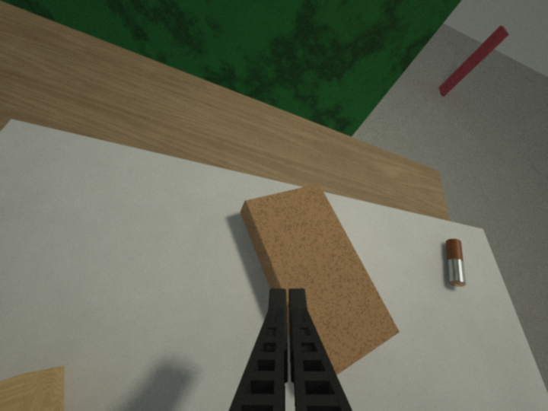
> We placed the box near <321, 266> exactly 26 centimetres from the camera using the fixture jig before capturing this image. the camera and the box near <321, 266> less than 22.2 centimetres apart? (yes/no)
no
